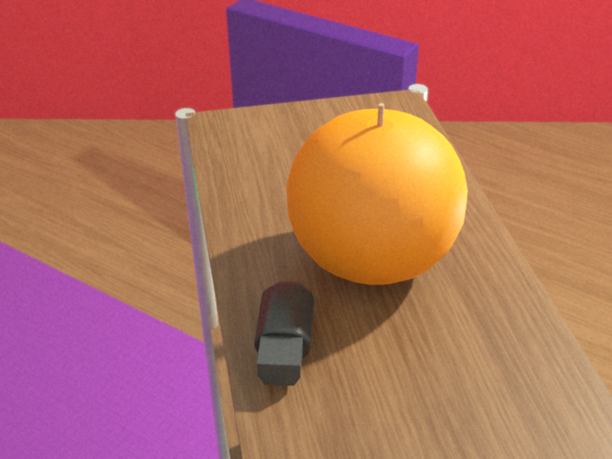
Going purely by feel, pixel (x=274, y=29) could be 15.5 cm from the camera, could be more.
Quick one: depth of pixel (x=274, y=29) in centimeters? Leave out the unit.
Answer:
197
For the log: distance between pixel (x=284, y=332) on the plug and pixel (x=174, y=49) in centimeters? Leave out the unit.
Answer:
299.8
